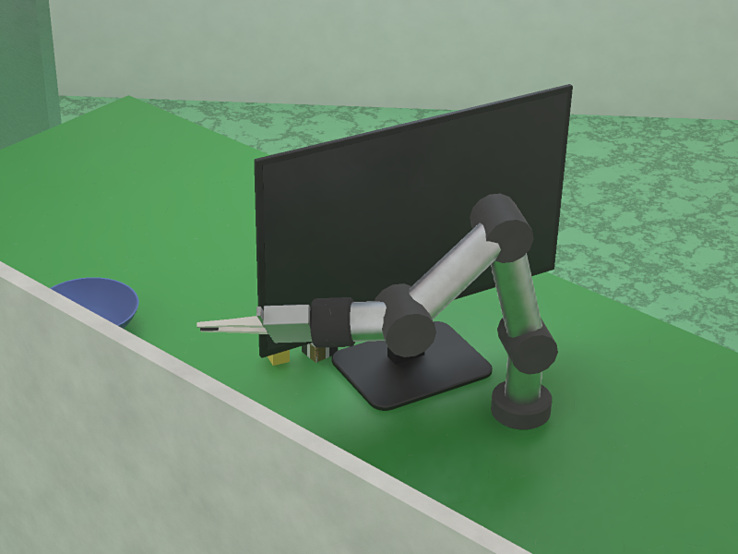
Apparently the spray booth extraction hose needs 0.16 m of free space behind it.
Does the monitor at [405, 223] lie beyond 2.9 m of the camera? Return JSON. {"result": false}
